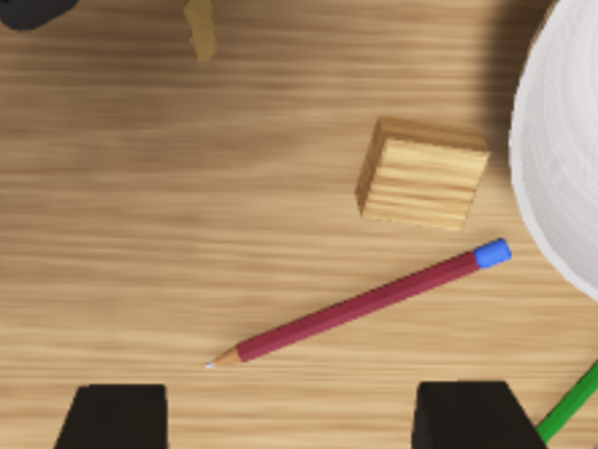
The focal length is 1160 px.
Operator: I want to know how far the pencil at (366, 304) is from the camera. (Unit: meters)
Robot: 0.4 m
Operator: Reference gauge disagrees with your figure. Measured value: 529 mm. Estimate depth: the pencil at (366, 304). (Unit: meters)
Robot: 0.529 m
